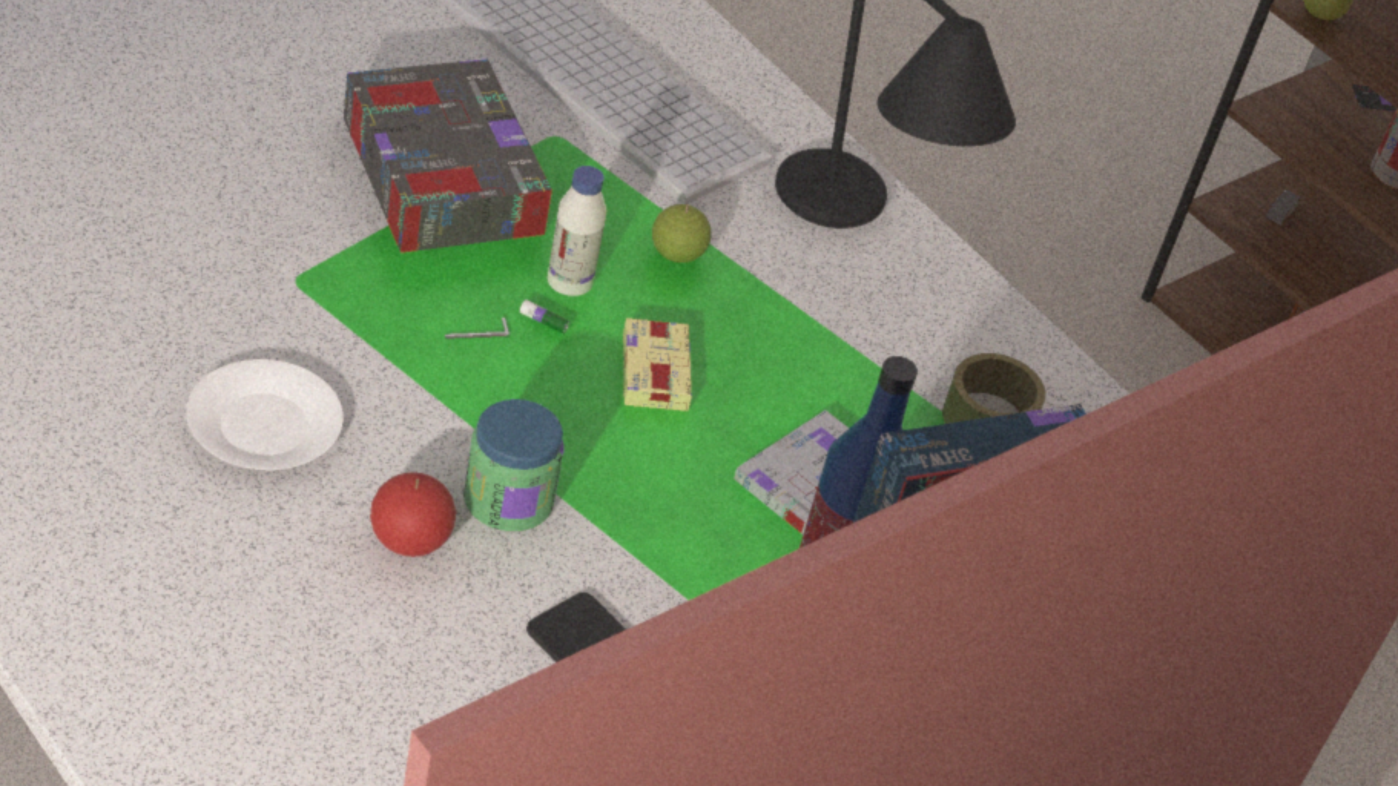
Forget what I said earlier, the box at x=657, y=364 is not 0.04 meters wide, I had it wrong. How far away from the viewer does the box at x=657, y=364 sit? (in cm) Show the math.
Real size: about 6.5 cm
Opposite edges: (623, 364), (689, 364)
Size in pixels = 689 - 623 = 66 px
Focal length: about 2510 px
Depth = focal length * real size / size in pixels = 2510 * 6.5 / 66 = 247.2 cm
